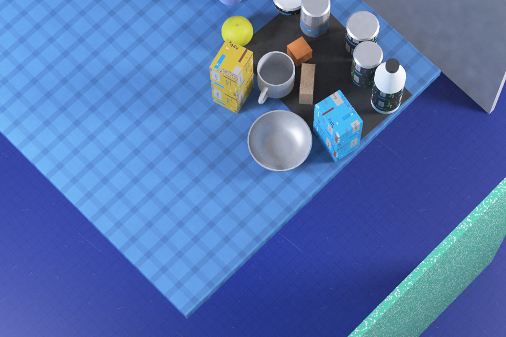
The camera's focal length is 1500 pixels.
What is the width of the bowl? 0.14 m
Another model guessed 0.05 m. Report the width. 0.14 m
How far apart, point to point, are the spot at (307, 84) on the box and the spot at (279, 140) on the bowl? 0.14 m
